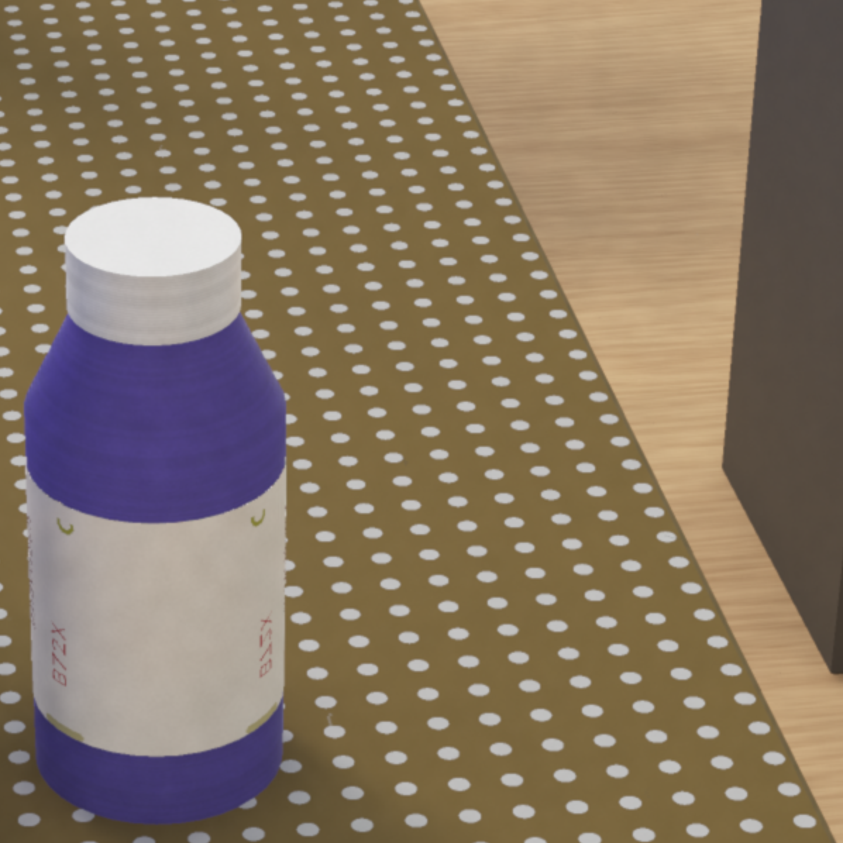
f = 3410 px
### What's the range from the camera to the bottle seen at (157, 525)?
582mm.

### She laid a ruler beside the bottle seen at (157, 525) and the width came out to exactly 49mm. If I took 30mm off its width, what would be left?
19mm.

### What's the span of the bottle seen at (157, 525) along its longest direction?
123mm.

